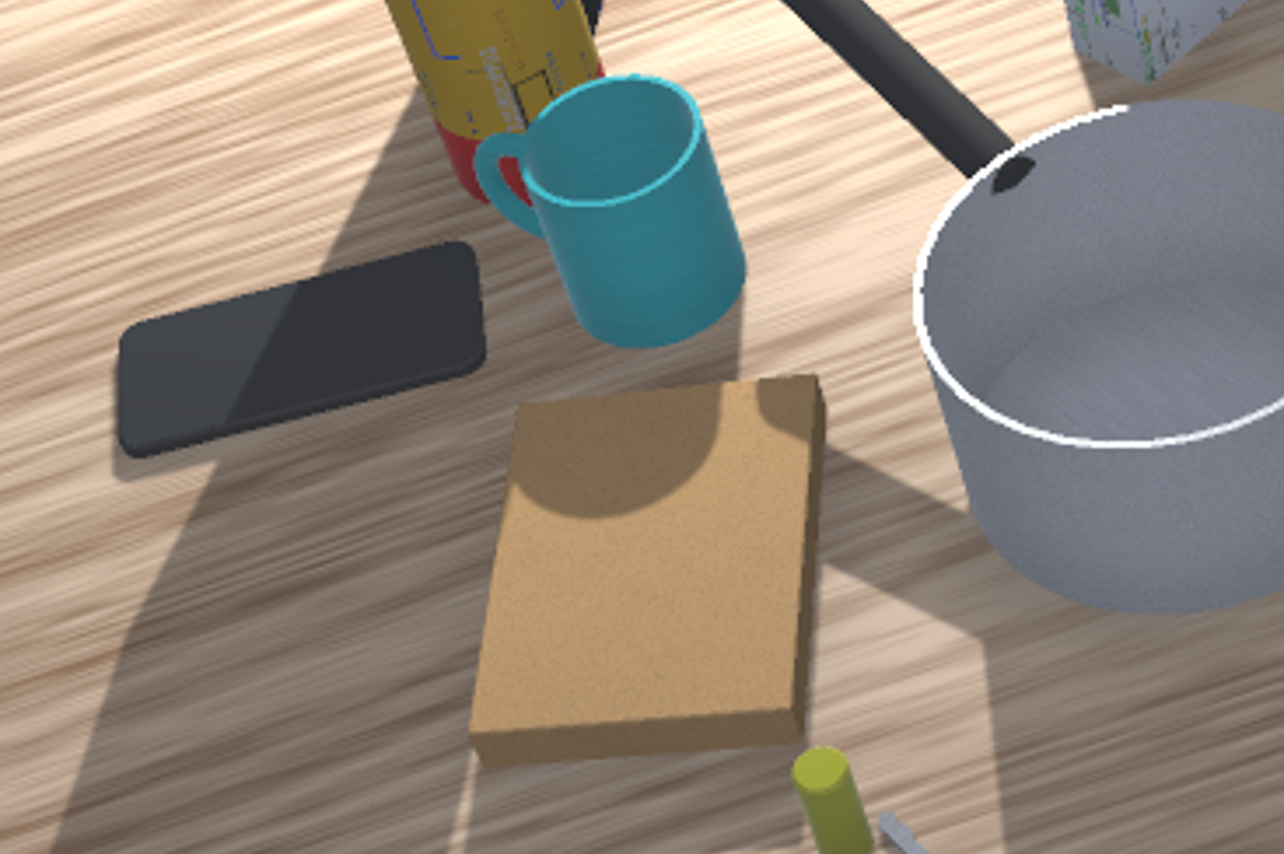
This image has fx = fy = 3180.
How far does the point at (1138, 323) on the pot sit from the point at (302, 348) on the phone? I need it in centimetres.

Approx. 35 centimetres.

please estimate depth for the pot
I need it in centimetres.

Approx. 123.4 centimetres.

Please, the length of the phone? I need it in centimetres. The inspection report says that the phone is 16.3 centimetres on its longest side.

16.3 centimetres.

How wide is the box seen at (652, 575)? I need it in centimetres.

Approx. 13 centimetres.

